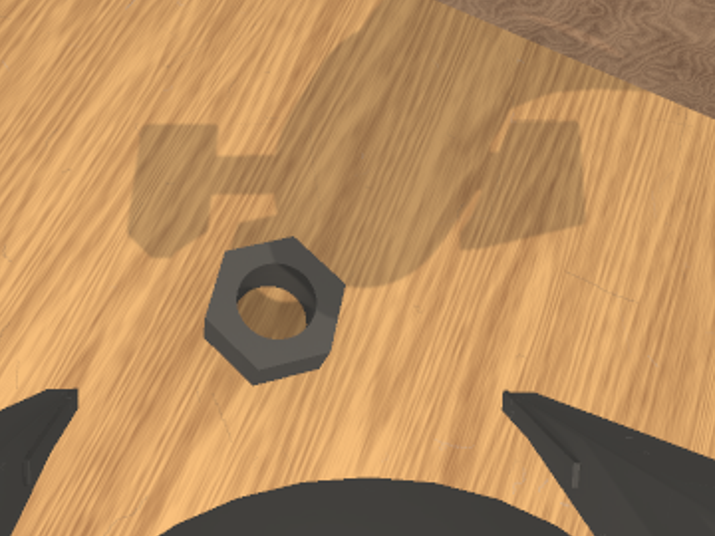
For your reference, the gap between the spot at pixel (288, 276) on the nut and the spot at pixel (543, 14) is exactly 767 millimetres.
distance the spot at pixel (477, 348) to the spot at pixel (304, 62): 155 millimetres
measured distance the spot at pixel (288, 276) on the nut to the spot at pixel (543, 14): 767 millimetres
